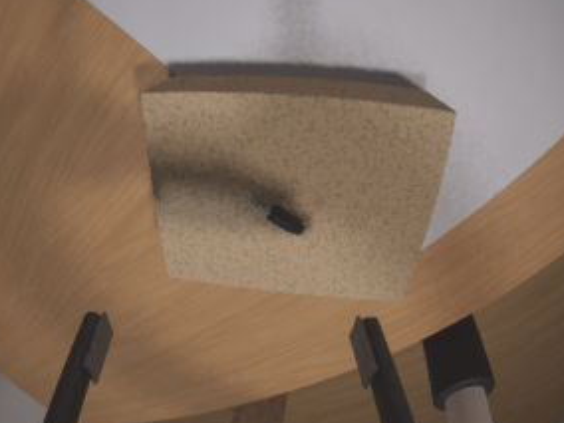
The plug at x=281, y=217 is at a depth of 190 millimeters.
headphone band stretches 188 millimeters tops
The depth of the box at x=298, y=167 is 183 millimeters.
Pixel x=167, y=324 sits 363 millimeters from the camera.
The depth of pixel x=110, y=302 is 357 millimeters.
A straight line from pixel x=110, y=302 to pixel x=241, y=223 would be 254 millimeters long.
